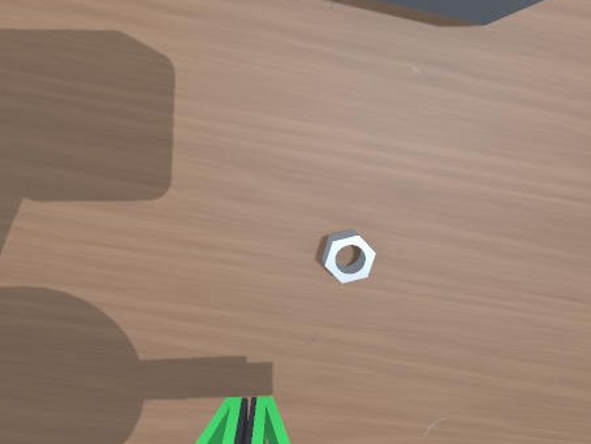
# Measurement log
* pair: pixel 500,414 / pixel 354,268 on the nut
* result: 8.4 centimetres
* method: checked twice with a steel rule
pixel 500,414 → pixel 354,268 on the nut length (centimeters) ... 8.4
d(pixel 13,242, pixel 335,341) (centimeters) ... 10.9
